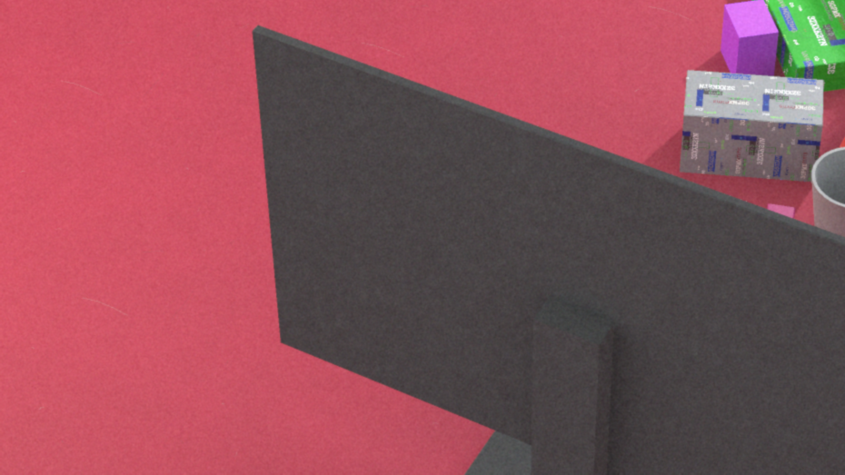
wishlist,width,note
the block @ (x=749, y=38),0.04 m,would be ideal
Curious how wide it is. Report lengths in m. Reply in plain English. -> In reality, the block @ (x=749, y=38) is 0.06 m wide.
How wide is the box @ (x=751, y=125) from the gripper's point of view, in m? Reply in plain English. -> Measured across, the box @ (x=751, y=125) comes to 0.13 m.
